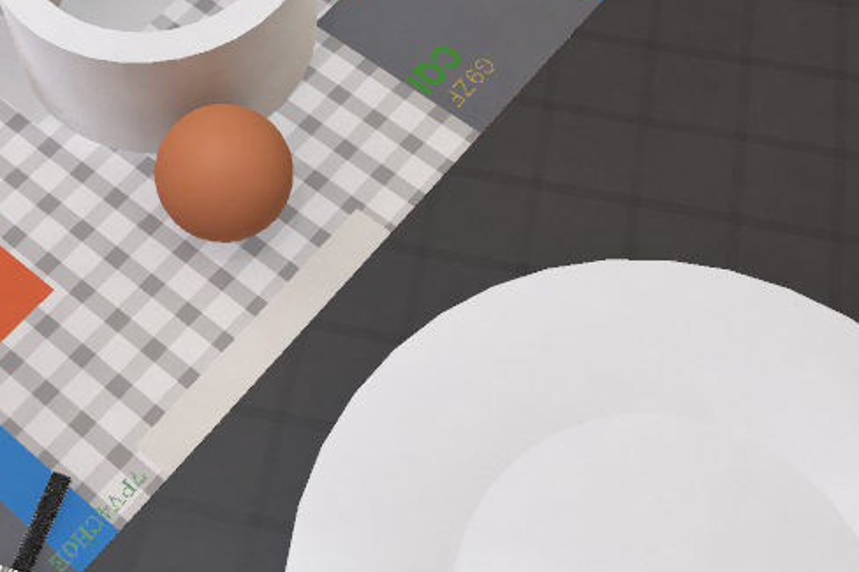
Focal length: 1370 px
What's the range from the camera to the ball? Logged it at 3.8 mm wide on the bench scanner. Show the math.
3.8 mm can't be right, so I'll go by the picture.
Physical size ≈ 3.8 cm
Edge pixels: (163, 143), (284, 203)
Apparent size = √((284 - 163)² + (203 - 143)²) = 135 px
Distance = focal length × physical size / apparent size = 1370 × 3.8 / 135 = 38.6 cm
